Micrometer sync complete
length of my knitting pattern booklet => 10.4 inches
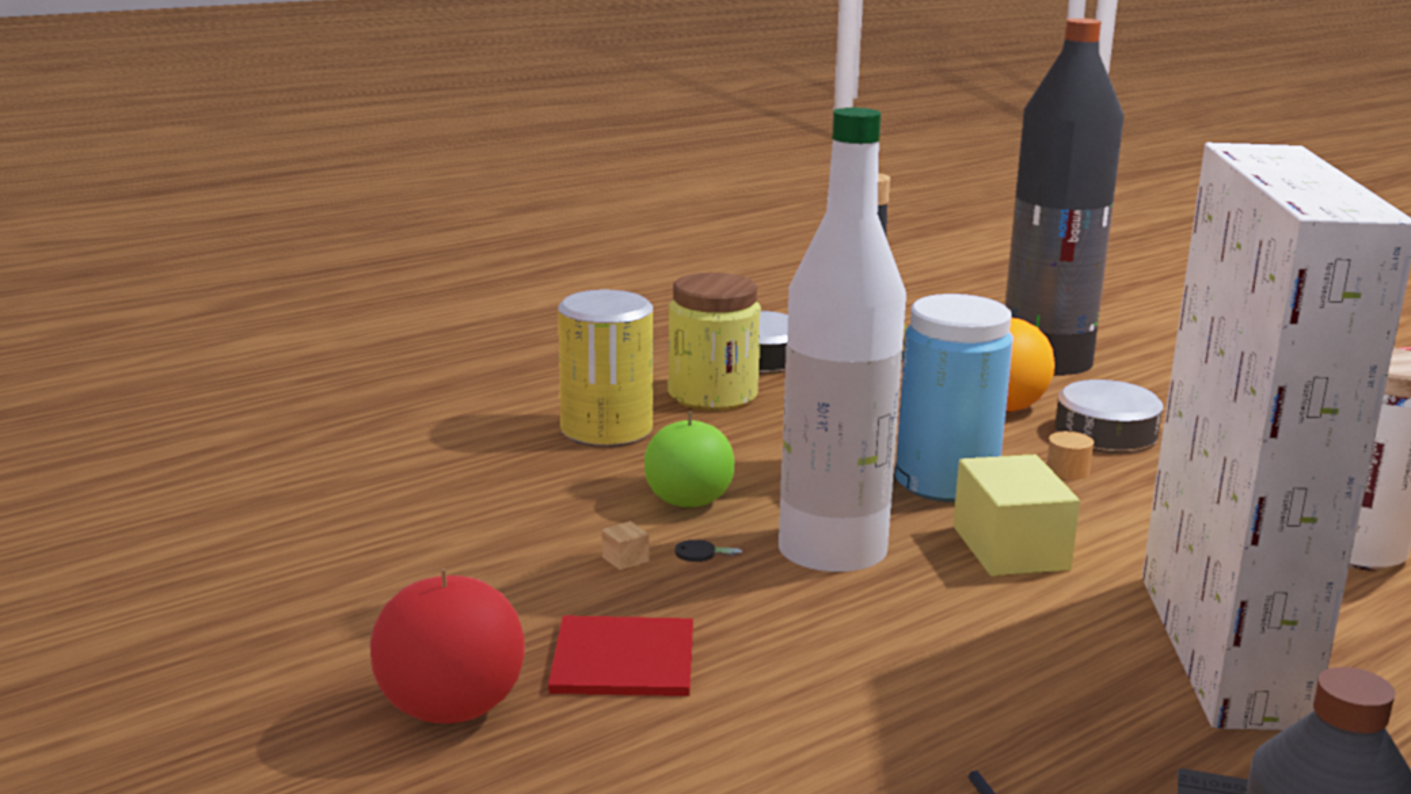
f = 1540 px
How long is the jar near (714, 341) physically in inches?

4.5

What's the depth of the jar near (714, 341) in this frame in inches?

50.1

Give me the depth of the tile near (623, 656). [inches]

36

